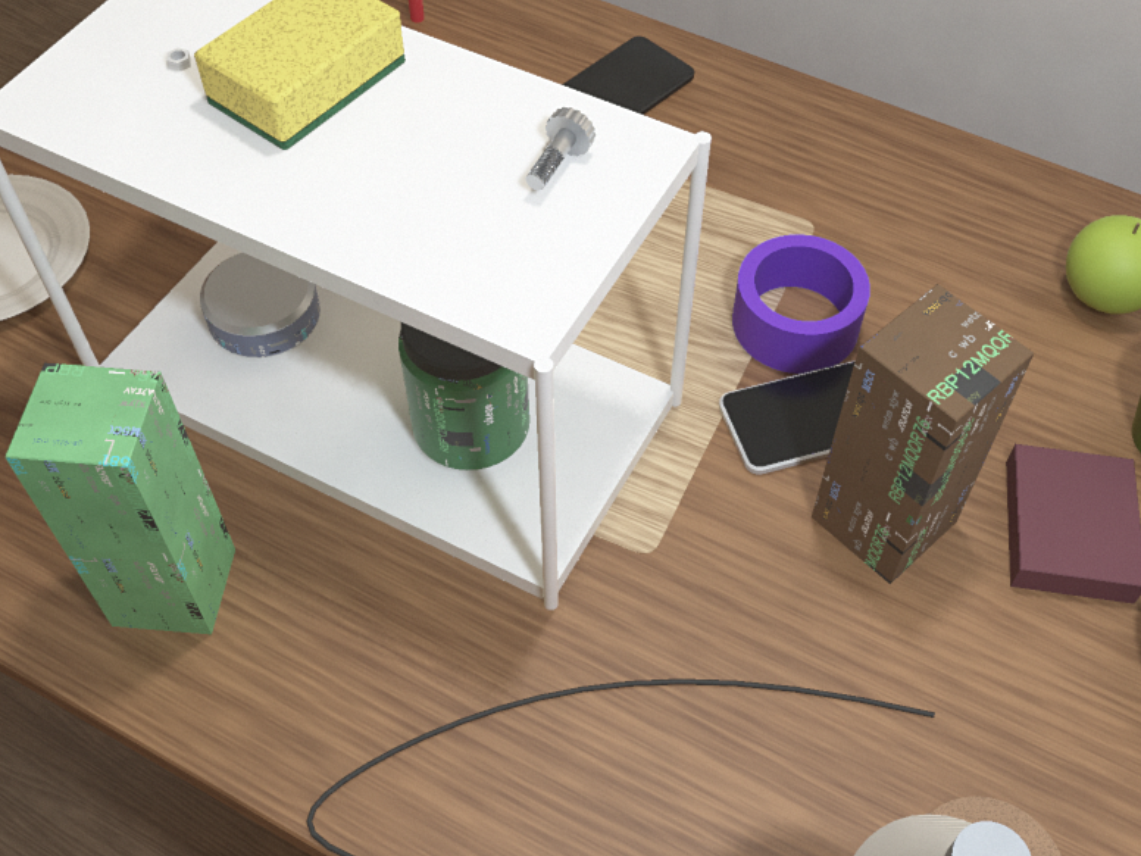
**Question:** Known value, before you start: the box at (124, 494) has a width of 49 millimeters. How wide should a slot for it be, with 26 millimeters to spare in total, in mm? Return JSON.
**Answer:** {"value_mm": 75}

